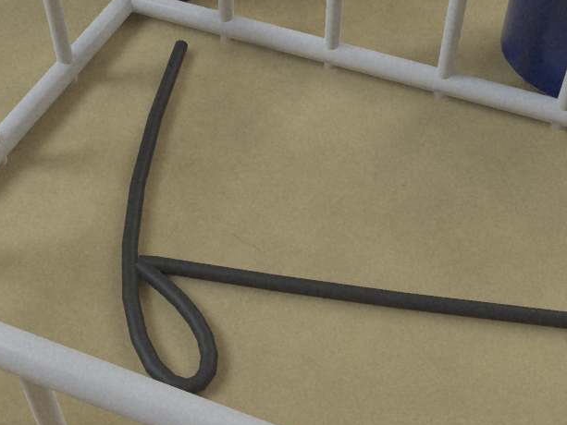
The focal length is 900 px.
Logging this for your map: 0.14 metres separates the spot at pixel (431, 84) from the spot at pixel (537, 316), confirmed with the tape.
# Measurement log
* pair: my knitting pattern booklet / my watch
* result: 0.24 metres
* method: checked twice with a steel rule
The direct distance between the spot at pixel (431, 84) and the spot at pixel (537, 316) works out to 0.14 metres.
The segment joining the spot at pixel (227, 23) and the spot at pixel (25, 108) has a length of 0.11 metres.
